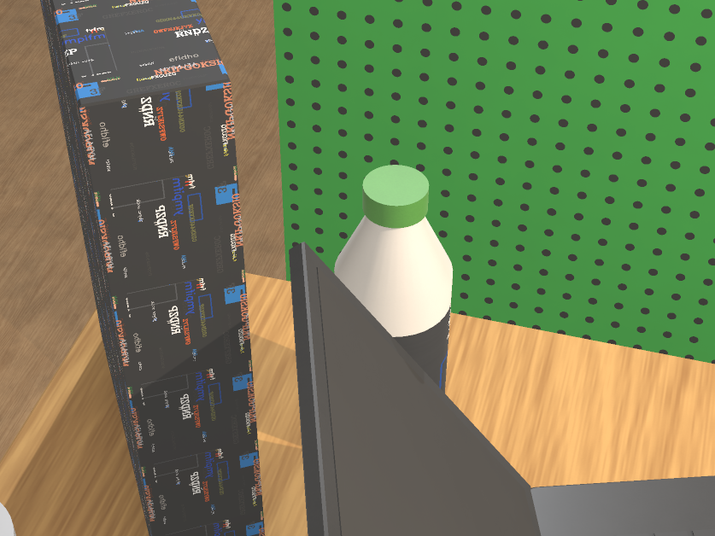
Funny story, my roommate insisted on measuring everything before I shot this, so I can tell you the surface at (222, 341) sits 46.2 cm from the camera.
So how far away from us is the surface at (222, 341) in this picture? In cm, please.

46.2 cm

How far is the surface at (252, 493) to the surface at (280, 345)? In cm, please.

approx. 14 cm

